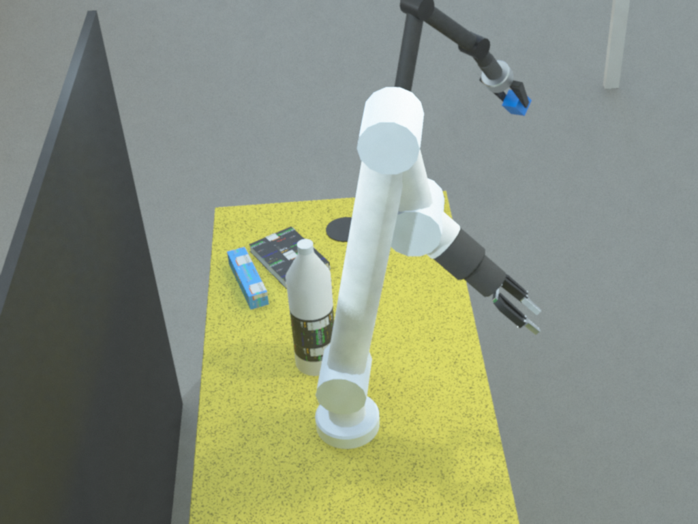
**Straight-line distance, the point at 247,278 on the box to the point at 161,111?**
roughly 7.4 ft

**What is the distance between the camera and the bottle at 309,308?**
Estimated at 6.6 ft.

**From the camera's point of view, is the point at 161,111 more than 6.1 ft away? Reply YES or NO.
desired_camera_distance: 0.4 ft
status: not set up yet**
YES

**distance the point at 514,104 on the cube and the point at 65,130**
About 3.9 ft apart.

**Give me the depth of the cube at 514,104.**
It's roughly 8.7 ft from the lens.

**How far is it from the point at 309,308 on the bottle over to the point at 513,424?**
I get 3.7 ft.

